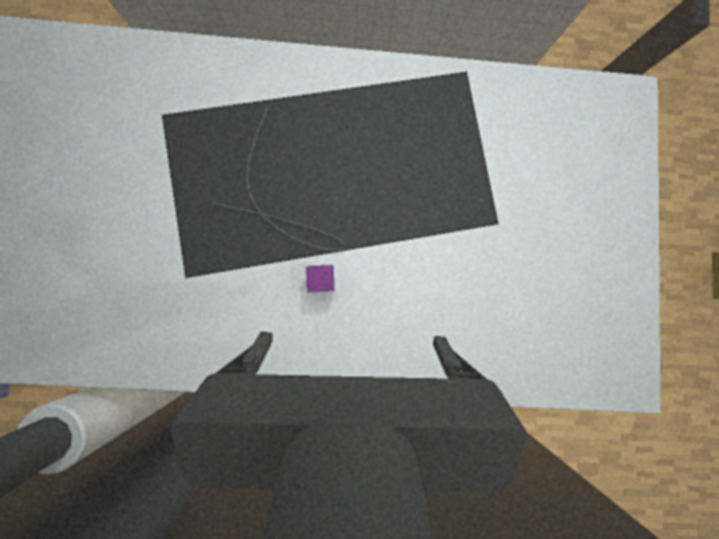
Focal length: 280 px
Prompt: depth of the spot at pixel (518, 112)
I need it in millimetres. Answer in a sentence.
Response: The scene depth at the spot at pixel (518, 112) is 451 mm.

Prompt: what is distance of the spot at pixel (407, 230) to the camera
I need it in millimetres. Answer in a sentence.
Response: The camera is separated from the spot at pixel (407, 230) by 431 mm.

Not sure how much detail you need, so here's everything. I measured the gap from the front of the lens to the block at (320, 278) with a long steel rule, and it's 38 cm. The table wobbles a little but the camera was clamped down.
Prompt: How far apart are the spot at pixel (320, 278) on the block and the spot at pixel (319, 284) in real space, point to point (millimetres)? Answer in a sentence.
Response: Going straight from the spot at pixel (320, 278) on the block to the spot at pixel (319, 284) covers 8 mm.

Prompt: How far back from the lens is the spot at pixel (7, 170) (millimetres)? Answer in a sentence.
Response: The spot at pixel (7, 170) has a depth from the camera of 408 mm.

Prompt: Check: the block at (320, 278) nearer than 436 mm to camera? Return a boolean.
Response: true

